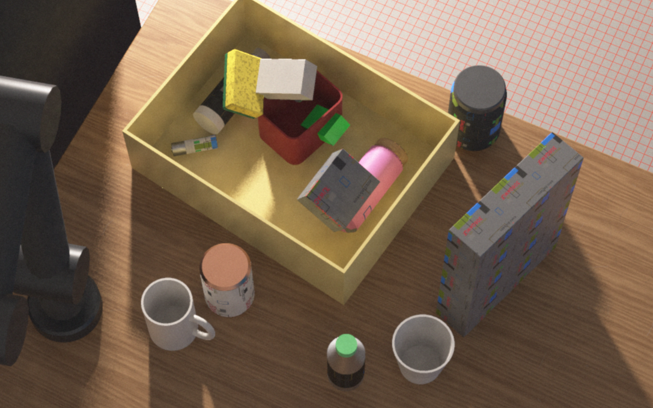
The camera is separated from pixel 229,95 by 2.3 metres.
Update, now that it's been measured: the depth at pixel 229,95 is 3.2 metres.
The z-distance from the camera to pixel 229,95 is 3.2 metres.
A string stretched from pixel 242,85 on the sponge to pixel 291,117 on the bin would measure 0.2 metres.
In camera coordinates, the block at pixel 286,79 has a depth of 3.2 metres.
